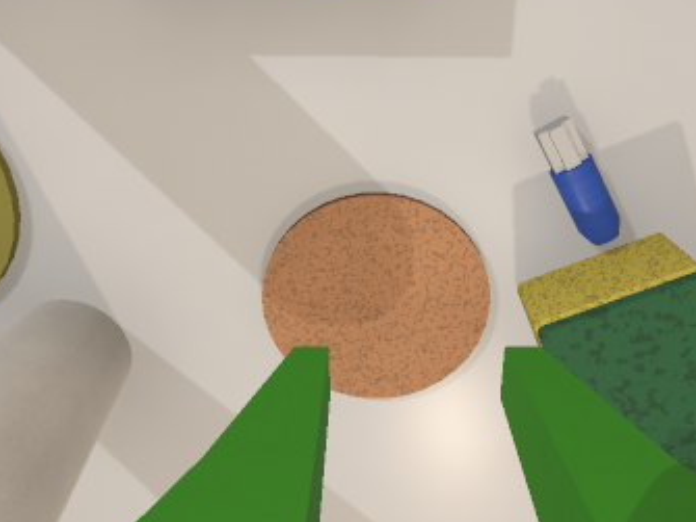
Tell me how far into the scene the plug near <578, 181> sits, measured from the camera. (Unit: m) 0.187
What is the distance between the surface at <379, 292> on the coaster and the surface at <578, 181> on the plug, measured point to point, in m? 0.08
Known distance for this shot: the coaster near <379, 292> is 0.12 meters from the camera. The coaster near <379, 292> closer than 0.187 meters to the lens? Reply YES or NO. YES
